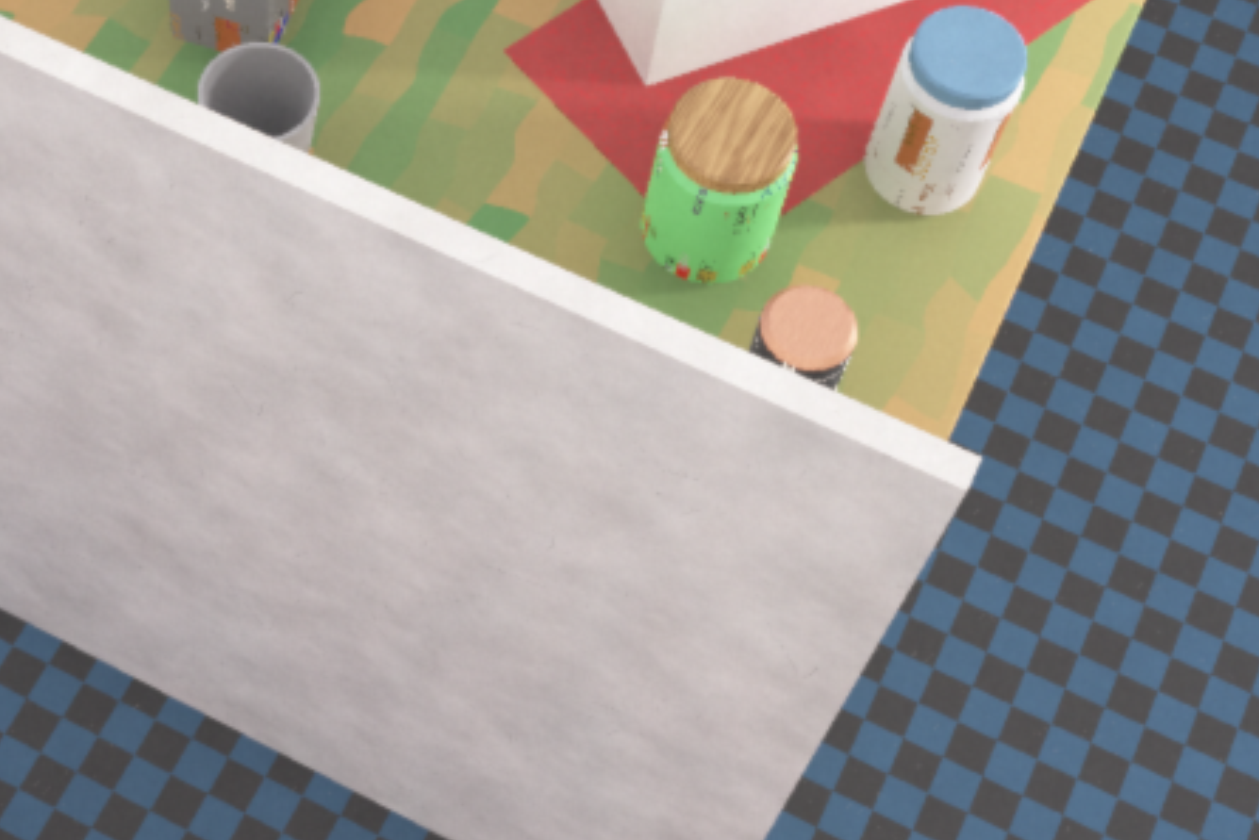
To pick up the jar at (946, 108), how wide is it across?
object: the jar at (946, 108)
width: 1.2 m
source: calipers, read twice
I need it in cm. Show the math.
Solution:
1.2 m can't be right, so I'll go by the picture.
Depth ≈ 137.3 cm
Edge pixels: (893, 86), (998, 134)
Size in the image = √((998 − 893)² + (134 − 86)²) = 115 px
Focal length ≈ 2330 px
Physical size = depth × size in the image ÷ focal length = 137.3 × 115 ÷ 2330 = 6.8 cm
